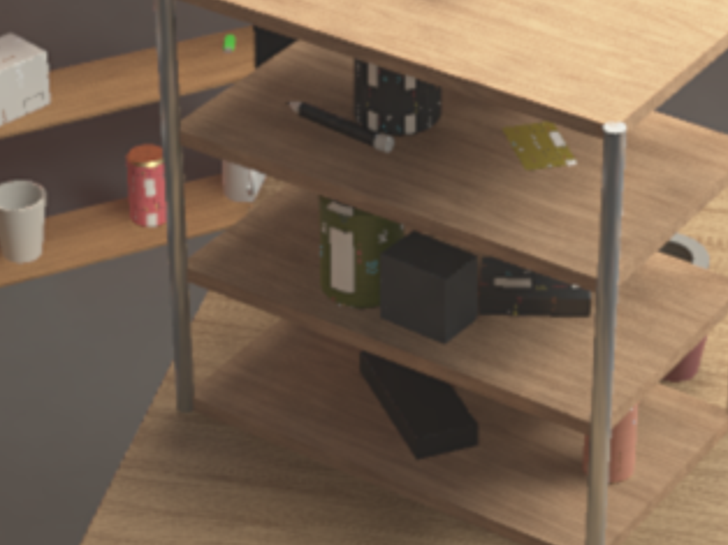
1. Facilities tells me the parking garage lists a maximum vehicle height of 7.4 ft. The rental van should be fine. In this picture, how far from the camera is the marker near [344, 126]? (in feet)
9.1
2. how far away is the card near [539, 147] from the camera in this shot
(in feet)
9
